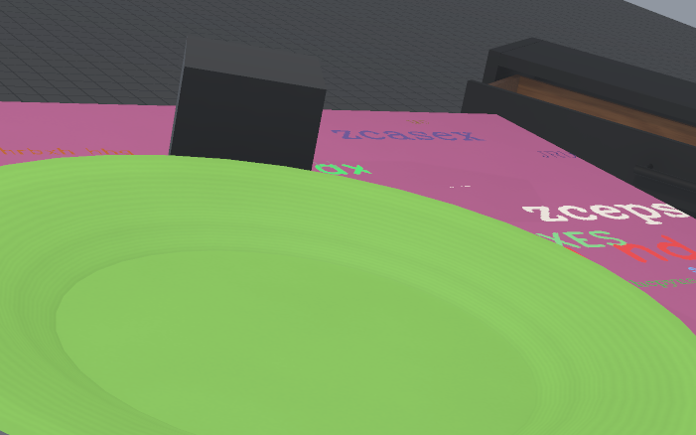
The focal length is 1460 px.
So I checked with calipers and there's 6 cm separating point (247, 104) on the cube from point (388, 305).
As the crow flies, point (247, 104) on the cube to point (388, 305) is 6 cm.
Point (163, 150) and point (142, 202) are 6.4 cm apart.
